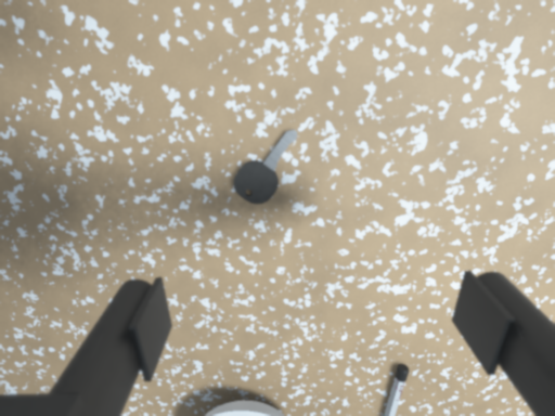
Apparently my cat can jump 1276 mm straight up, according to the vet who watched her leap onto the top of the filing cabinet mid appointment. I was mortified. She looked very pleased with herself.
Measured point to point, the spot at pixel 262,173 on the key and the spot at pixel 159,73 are 72 mm apart.
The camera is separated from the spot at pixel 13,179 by 188 mm.
